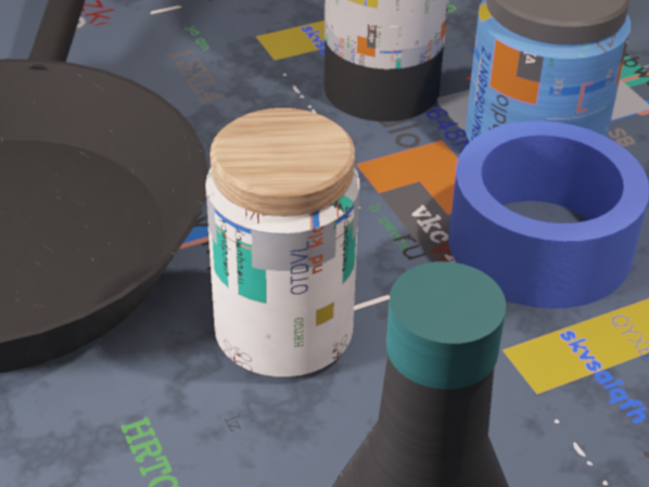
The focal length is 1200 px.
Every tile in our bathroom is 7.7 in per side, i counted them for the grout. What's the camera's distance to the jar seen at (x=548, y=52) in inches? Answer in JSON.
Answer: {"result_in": 25.9}
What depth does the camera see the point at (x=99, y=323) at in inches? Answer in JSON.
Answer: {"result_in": 23.3}
